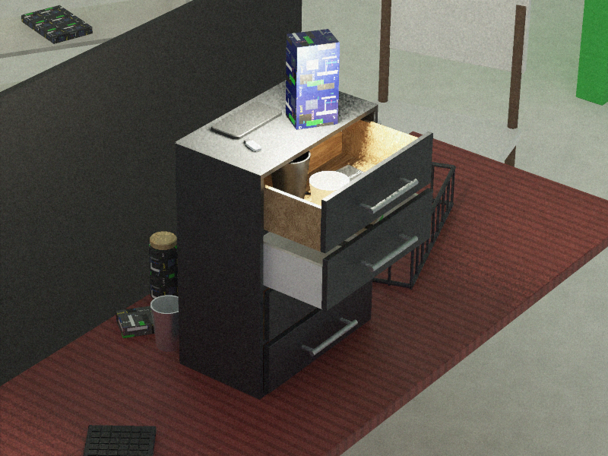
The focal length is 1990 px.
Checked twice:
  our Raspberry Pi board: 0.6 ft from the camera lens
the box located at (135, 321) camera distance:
13.5 ft
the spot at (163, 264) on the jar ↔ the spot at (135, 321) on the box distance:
0.5 ft
